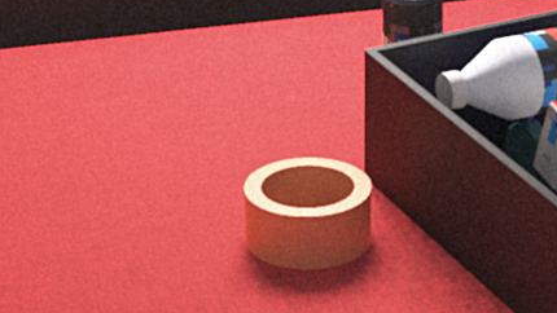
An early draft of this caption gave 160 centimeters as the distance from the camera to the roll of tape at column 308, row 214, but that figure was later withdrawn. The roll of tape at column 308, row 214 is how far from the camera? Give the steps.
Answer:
Physical size ≈ 10.0 cm
Edge pixels: (245, 213), (371, 213)
Apparent size = 371 − 245 = 126 px
Focal length ≈ 2330 px
Depth = focal length × physical size ÷ apparent size = 2330 × 10.0 ÷ 126 = 184.9 cm
